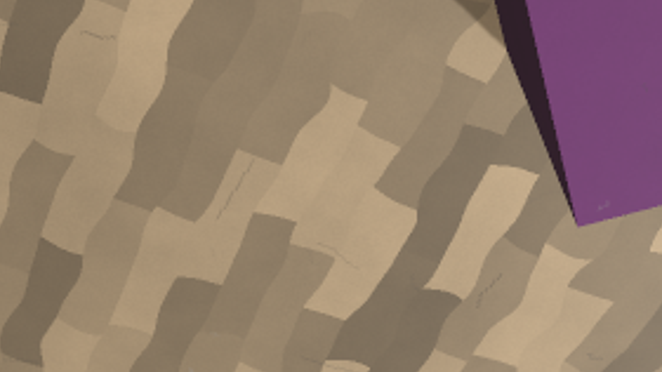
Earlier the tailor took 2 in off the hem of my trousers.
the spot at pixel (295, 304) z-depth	14 in.
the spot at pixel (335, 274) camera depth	13 in.
